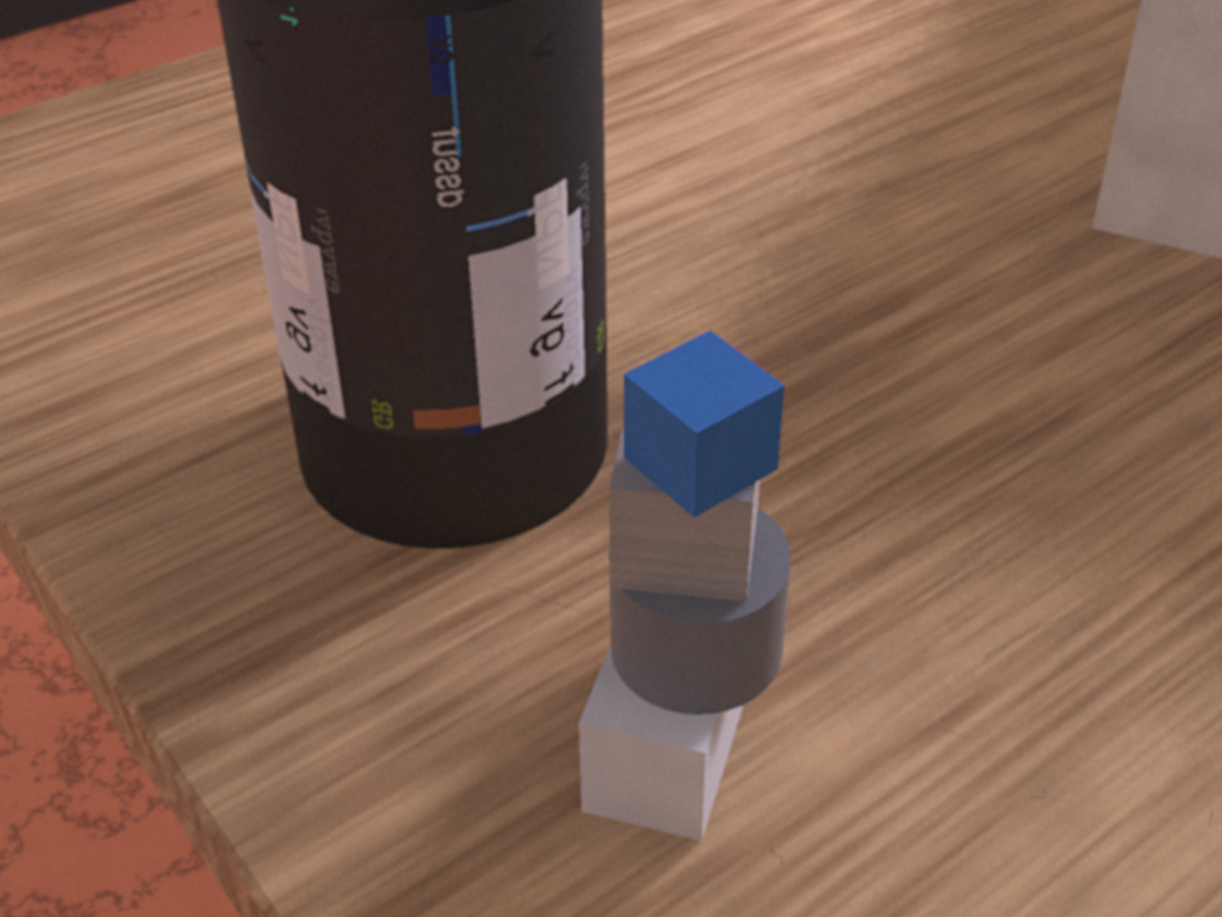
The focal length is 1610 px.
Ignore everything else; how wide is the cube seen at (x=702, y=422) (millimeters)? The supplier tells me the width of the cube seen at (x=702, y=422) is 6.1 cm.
61 mm

